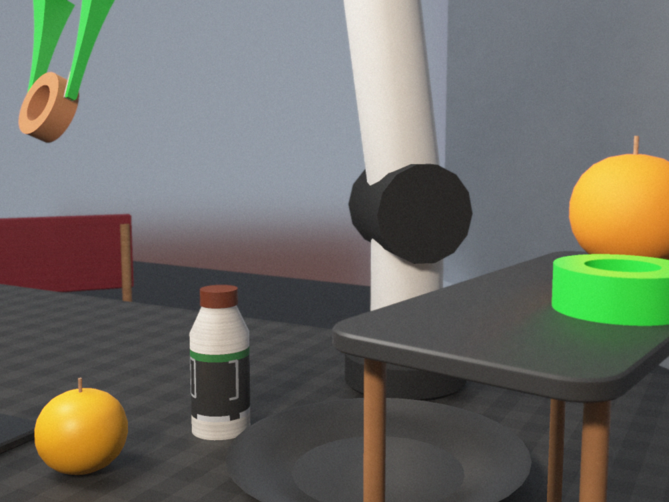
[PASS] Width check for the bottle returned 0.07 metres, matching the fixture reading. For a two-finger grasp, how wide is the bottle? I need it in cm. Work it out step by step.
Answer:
True size = 7.0 cm, as given
There's nothing to calculate: the width is 7.0 cm.
